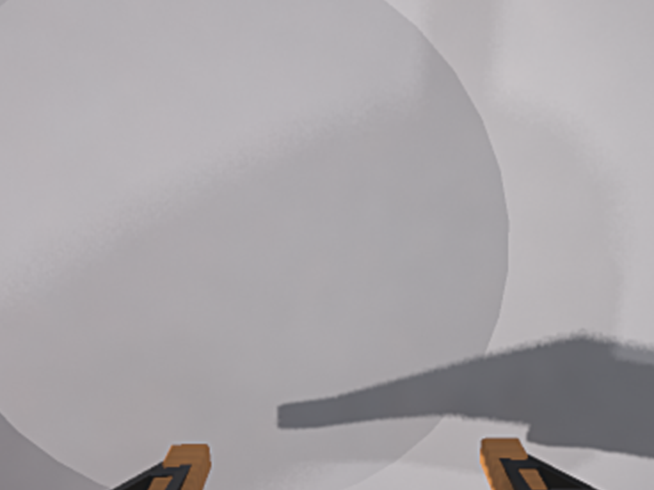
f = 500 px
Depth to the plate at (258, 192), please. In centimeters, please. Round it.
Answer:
12 cm
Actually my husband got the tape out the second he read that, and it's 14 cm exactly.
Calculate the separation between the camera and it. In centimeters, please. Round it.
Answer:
14 cm
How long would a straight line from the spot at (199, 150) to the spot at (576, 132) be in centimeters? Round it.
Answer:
10 cm
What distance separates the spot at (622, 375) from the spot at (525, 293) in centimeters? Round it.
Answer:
4 cm
